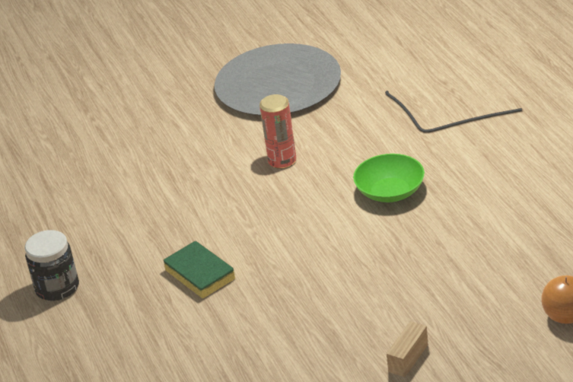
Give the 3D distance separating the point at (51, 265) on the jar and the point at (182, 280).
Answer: about 0.7 feet
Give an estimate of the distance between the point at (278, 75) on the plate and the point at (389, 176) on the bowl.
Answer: about 1.4 feet
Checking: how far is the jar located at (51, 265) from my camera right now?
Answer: about 8.7 feet
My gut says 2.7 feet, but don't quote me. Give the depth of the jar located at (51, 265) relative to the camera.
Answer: about 8.7 feet
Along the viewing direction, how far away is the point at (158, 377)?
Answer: about 8.2 feet
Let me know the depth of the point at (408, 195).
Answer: about 9.1 feet
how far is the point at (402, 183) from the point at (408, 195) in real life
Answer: about 0.2 feet
